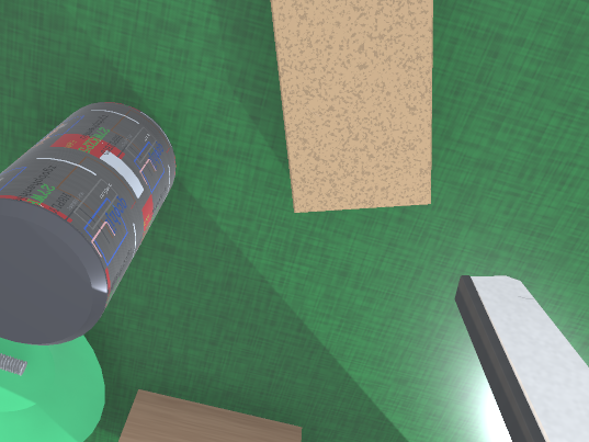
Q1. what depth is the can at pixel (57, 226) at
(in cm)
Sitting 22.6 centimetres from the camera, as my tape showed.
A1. 22.6 centimetres

